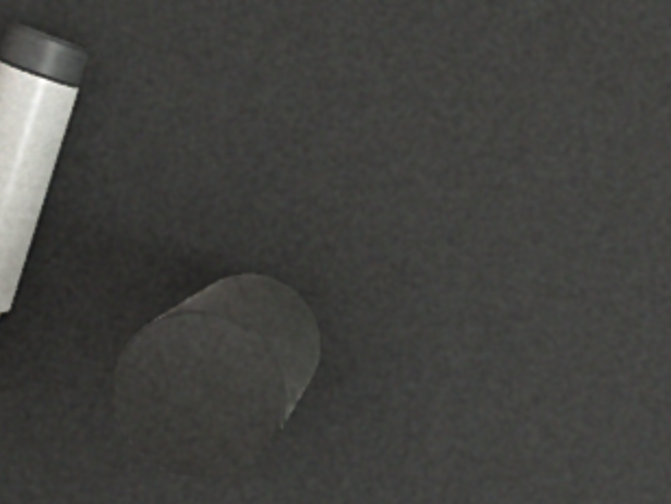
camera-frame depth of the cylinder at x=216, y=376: 8.5 inches
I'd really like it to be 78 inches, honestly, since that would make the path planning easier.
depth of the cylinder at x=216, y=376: 8.5 inches
